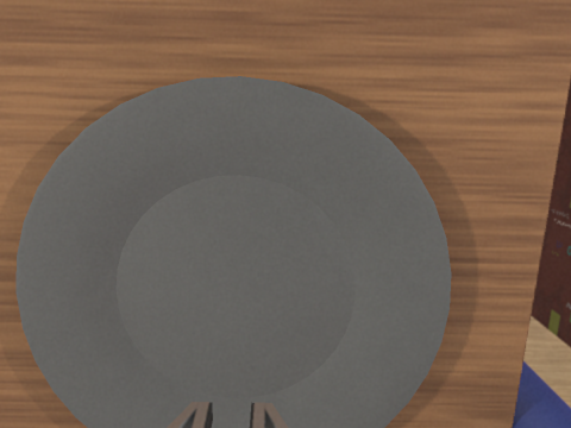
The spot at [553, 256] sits 31.7 inches from the camera.
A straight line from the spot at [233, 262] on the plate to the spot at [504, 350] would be 6.9 inches long.
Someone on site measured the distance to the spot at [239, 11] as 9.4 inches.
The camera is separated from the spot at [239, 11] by 9.4 inches.
